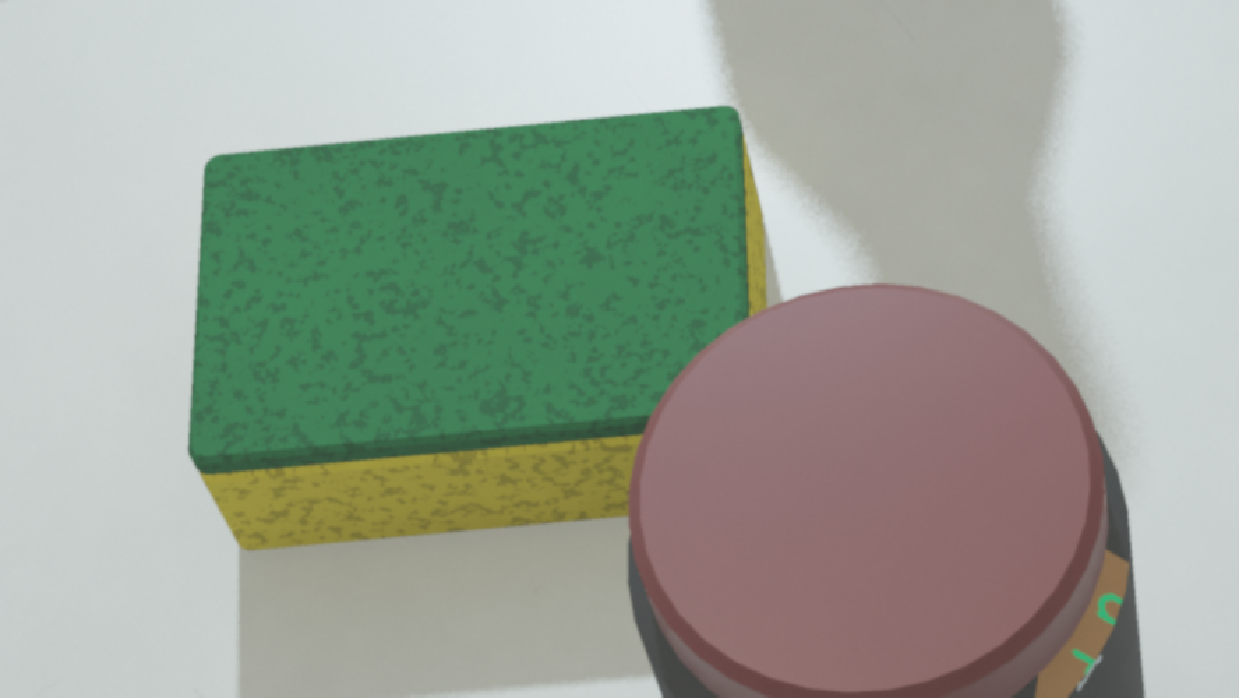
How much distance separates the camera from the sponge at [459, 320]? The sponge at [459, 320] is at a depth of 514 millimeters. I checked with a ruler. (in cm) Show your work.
Depth ≈ 51.4 cm (given)
Answer: 51.4 cm
